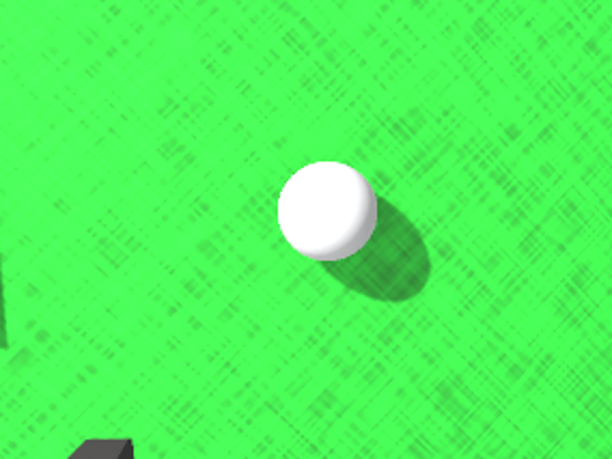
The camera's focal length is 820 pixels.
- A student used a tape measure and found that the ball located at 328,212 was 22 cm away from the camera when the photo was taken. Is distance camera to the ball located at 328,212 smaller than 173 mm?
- no
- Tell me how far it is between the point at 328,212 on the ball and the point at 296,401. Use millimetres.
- 67 mm
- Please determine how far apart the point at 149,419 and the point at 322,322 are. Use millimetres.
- 57 mm
